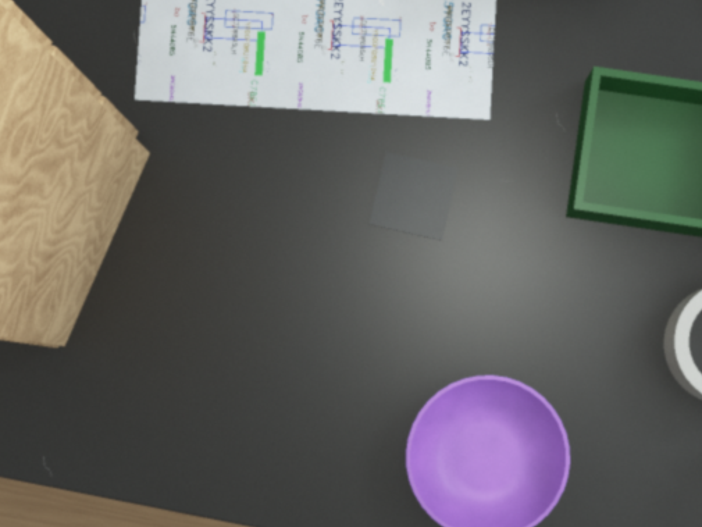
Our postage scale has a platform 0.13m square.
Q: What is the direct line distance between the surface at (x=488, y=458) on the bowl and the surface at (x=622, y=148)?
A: 0.28m
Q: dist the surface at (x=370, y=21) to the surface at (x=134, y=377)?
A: 0.36m
